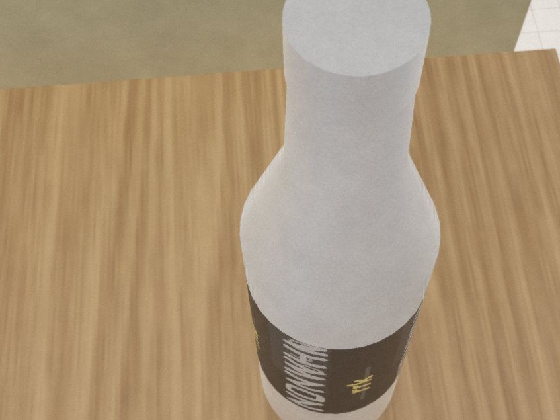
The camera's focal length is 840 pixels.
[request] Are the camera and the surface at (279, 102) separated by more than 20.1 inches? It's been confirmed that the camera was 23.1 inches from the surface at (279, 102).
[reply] yes
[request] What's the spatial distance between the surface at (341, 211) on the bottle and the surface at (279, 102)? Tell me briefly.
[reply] 12.6 inches
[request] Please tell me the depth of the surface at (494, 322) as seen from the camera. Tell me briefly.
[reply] The depth is 19.9 inches.
